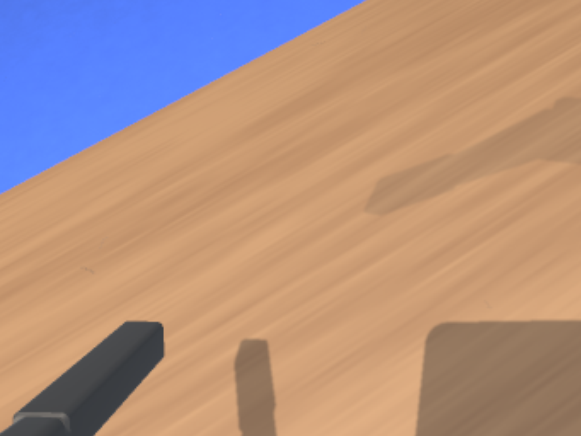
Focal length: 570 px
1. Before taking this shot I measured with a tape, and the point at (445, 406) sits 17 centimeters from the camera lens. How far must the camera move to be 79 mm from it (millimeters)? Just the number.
91
